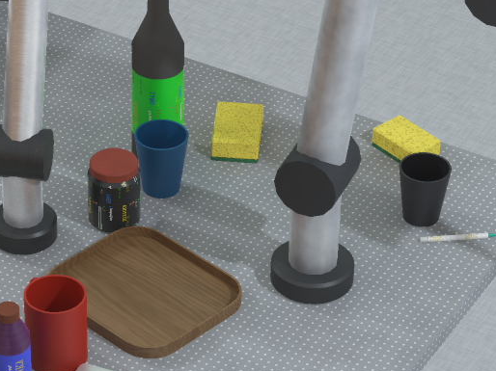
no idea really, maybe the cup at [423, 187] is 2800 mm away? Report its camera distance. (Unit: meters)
Along the camera's viewing axis, the cup at [423, 187] is 3.37 meters out.
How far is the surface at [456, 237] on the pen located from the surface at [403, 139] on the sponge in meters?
As the crow flies, the surface at [456, 237] on the pen to the surface at [403, 139] on the sponge is 0.22 meters.
